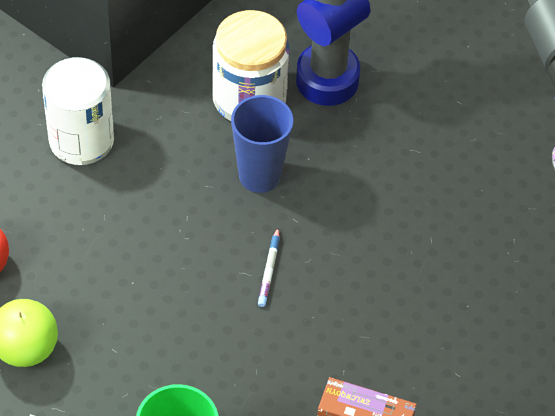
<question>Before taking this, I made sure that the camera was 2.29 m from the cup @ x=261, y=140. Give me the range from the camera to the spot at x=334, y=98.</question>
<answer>2.36 m.</answer>
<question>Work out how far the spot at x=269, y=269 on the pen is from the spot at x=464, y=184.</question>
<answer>0.29 m.</answer>
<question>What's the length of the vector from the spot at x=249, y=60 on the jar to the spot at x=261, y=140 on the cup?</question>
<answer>0.11 m.</answer>
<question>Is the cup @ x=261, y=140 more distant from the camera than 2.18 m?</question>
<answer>Yes.</answer>
